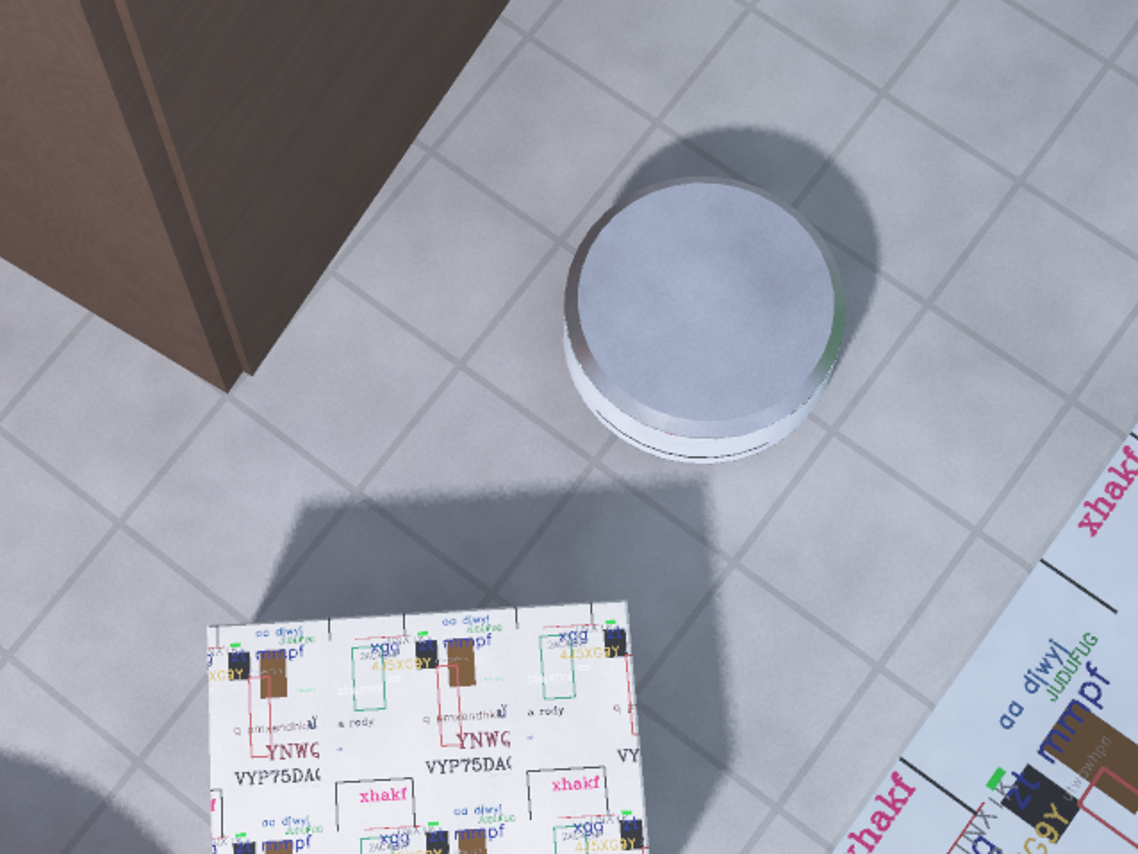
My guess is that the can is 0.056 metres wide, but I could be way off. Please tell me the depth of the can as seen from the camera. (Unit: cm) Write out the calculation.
Actual span ≈ 8.4 cm
Edges: (564, 320), (844, 320)
Span in the image = 844 - 564 = 280 px
Focal length ≈ 2370 px
Distance = focal length × actual span / span in the image = 2370 × 8.4 / 280 = 71.1 cm
